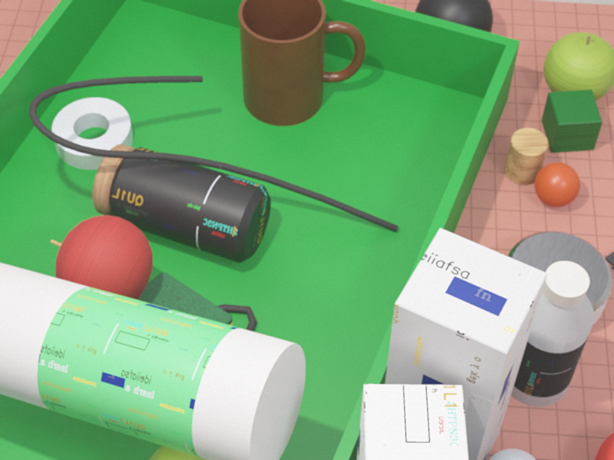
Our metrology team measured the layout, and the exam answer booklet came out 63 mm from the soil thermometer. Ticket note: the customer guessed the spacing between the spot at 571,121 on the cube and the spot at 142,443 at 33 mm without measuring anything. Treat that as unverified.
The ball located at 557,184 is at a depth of 970 mm.
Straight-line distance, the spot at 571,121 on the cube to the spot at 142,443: 460 mm.
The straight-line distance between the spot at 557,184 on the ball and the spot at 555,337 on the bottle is 203 mm.
